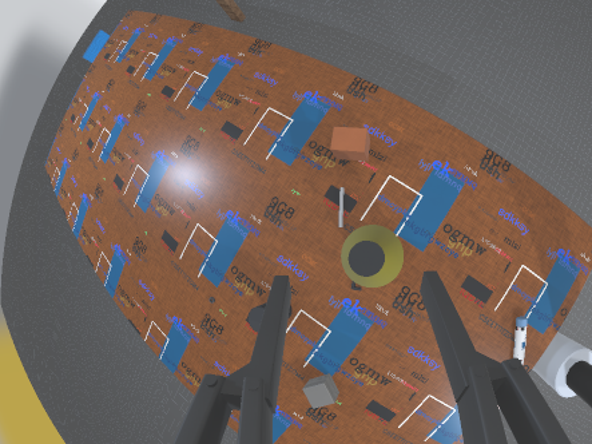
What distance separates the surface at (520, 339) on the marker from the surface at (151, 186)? Around 72.9 centimetres.
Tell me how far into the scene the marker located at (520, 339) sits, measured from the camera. Around 29.8 centimetres.
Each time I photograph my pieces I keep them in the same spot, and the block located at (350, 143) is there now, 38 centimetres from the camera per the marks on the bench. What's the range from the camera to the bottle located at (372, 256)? Around 22.8 centimetres.
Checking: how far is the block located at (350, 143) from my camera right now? 38 centimetres.
